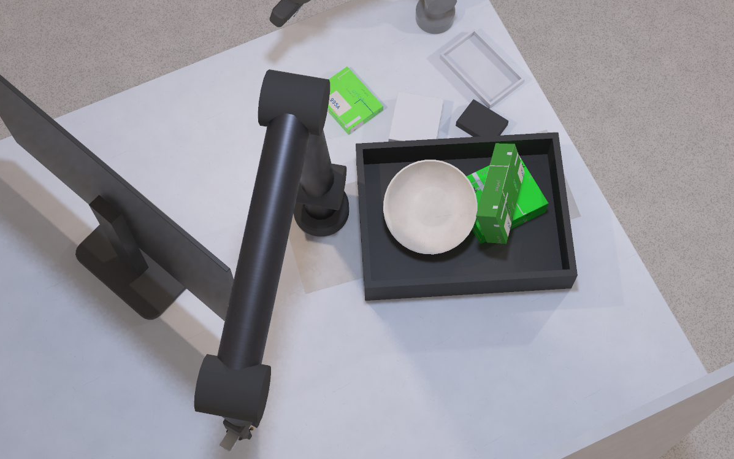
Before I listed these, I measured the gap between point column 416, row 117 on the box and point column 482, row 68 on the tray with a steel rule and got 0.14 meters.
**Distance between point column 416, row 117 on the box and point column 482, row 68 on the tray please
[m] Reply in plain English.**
Straight line: 0.14 meters.

